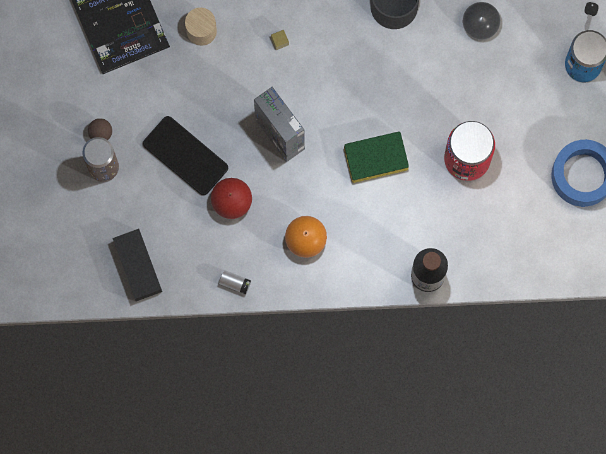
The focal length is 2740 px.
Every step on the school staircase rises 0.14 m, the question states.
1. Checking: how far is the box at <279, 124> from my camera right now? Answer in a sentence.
The box at <279, 124> sits about 4.62 m away.
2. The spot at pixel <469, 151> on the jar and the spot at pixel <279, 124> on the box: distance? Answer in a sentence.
The distance is about 0.33 m.
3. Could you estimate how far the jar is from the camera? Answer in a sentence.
It's 4.65 m away.
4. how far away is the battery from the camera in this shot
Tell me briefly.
Depth: 4.72 m.
